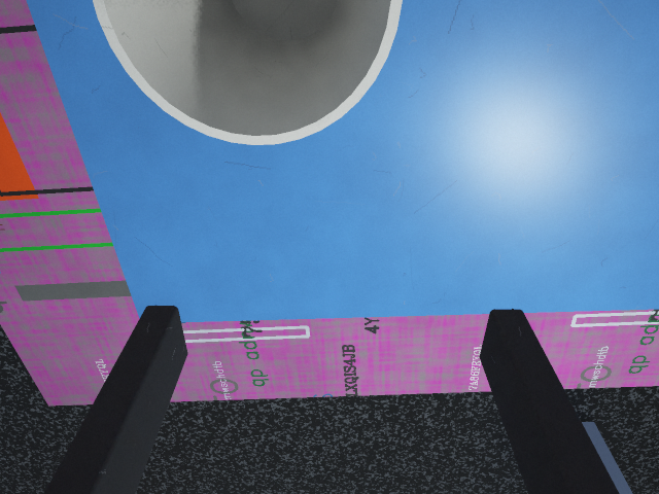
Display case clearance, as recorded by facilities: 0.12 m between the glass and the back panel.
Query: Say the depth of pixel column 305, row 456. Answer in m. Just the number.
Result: 1.714
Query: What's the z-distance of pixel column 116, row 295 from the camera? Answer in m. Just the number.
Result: 0.311
